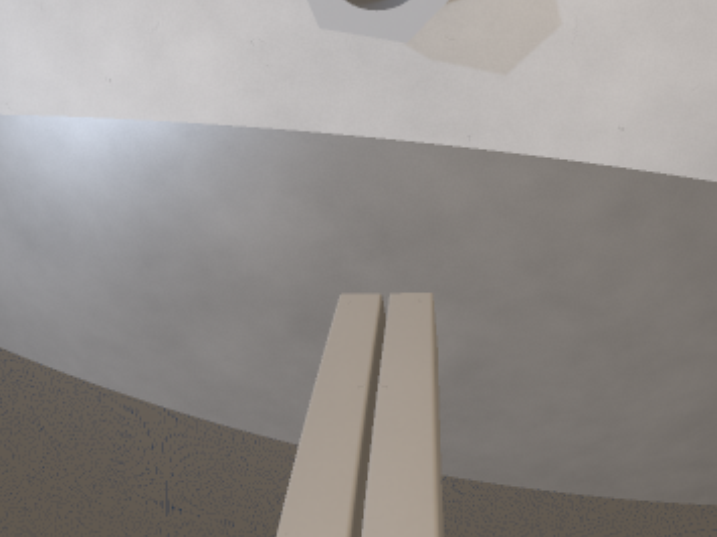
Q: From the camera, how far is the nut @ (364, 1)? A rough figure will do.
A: Its depth is about 14 centimetres.
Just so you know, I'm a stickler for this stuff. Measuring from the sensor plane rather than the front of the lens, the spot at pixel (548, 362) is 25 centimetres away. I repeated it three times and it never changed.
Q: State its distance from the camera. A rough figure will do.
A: The camera is 25 centimetres from the spot at pixel (548, 362).
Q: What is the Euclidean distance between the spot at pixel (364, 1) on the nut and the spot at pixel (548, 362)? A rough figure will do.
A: I get 18 centimetres.
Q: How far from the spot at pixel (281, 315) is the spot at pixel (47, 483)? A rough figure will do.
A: 257 centimetres
